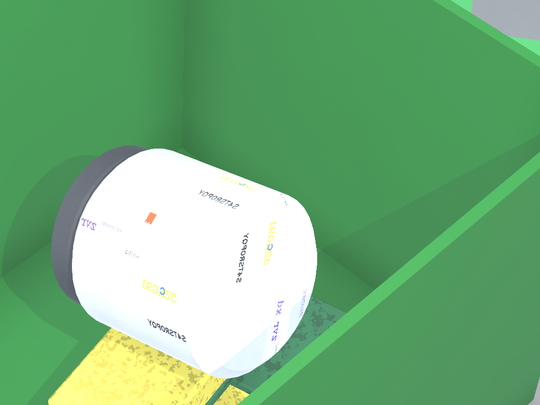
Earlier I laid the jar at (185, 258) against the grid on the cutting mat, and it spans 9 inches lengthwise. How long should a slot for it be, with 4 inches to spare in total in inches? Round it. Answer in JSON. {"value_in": 13}
